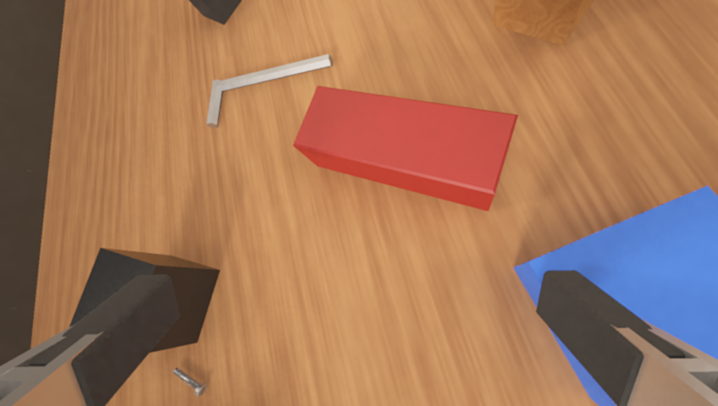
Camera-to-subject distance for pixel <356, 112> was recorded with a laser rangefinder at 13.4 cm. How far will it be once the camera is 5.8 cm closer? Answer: That comes to 7.6 cm.
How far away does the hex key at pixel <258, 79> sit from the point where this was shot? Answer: The range from the camera to the hex key at pixel <258, 79> is 19.2 cm.
